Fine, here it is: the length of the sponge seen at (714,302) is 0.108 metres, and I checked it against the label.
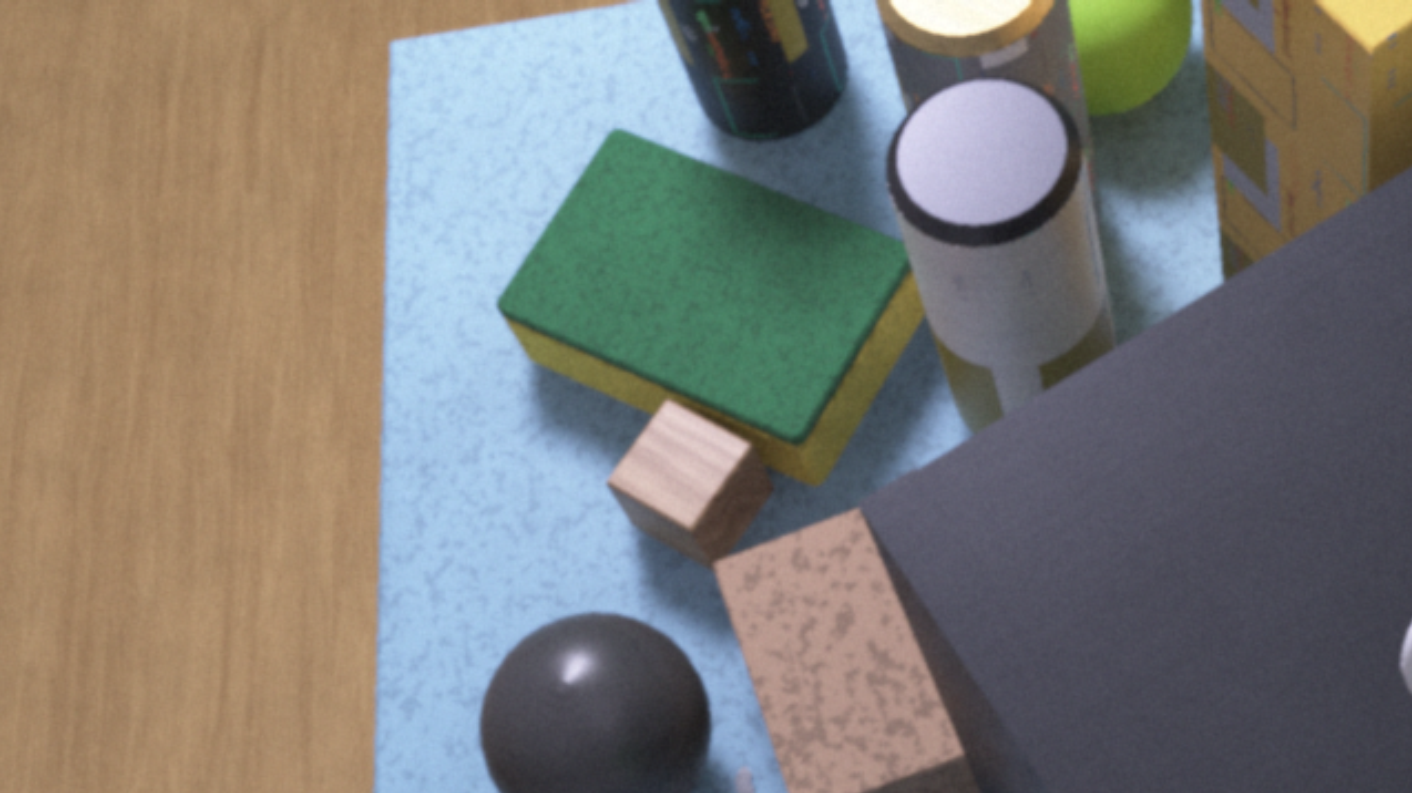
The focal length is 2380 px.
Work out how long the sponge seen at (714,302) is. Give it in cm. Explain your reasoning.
Physical span ≈ 10.8 cm (as stated)
No estimate is needed, so the answer is 10.8 cm.
